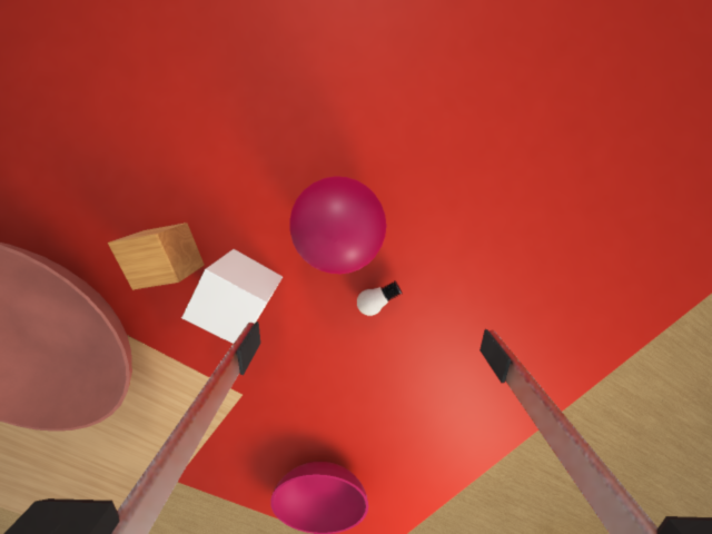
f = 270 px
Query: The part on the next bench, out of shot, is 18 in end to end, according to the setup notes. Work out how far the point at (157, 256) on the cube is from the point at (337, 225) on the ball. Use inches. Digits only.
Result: 5.4
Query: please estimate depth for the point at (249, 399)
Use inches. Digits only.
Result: 11.7
